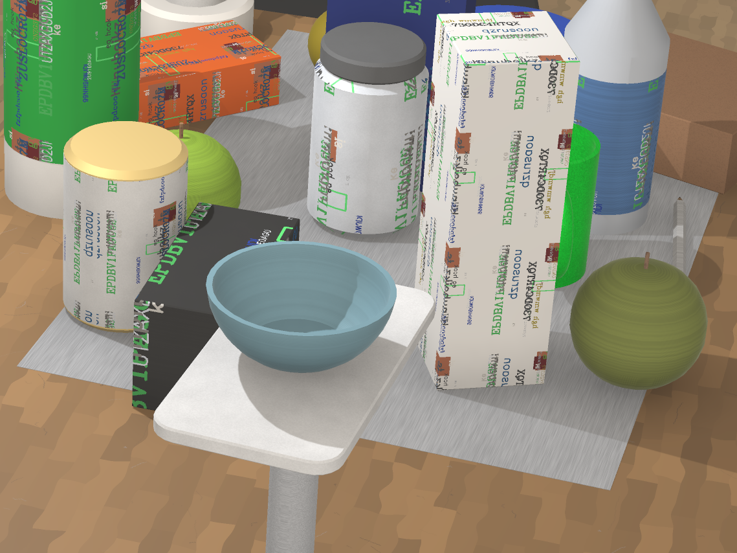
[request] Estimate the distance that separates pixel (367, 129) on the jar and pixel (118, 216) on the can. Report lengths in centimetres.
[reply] 20 cm
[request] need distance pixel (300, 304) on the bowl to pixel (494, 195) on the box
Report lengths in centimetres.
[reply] 22 cm
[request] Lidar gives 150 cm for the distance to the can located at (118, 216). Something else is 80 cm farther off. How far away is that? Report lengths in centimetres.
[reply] 230 cm
